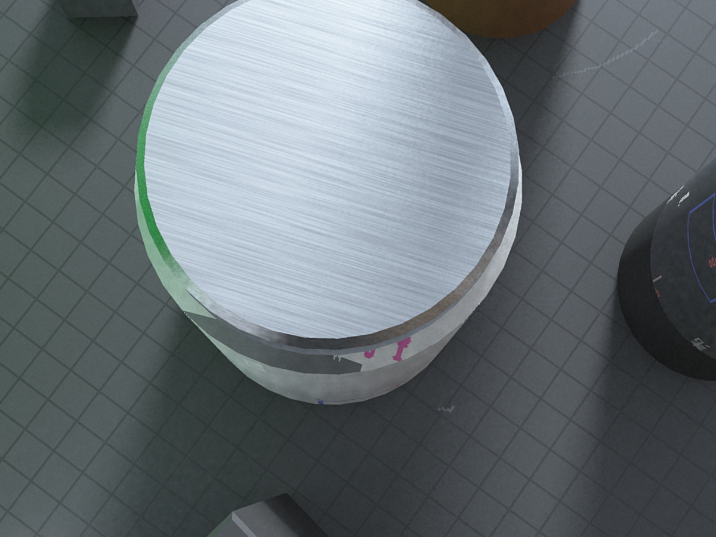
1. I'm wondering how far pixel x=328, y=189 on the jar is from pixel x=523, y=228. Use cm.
14.9
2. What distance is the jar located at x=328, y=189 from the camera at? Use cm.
23.5
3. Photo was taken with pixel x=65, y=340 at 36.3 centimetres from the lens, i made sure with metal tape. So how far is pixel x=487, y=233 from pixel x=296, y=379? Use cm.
6.3
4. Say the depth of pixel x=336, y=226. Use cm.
23.4
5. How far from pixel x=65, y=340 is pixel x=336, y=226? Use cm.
15.8
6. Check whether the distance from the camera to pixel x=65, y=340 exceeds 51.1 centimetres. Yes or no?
No
